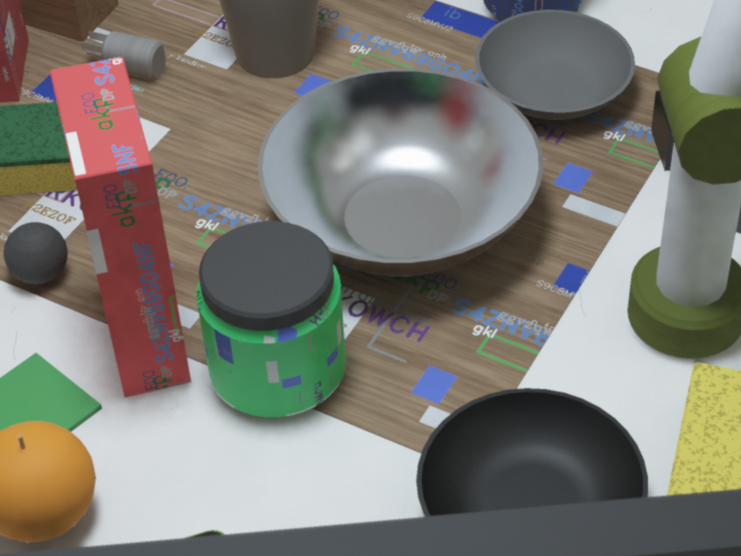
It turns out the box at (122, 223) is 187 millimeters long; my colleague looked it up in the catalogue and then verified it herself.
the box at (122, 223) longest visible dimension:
187 millimeters
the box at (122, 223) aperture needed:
37 millimeters
